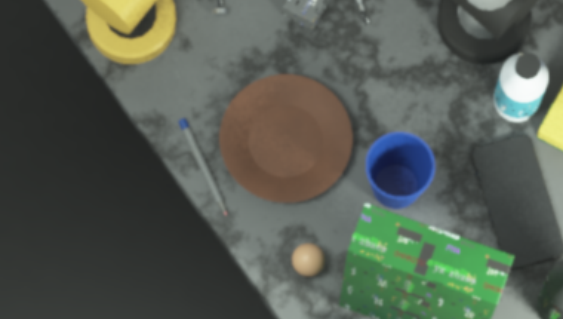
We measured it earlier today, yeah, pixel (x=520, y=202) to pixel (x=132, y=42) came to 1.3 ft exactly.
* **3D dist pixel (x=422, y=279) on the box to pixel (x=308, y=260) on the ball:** 0.7 ft
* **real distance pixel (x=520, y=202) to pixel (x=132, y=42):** 1.3 ft
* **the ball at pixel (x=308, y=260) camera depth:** 8.5 ft
